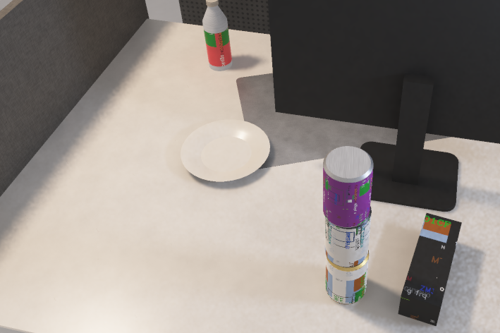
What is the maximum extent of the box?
19.7 cm
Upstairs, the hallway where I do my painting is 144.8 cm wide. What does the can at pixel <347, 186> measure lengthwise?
12.5 cm
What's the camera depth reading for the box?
105.2 cm
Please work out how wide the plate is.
19.6 cm
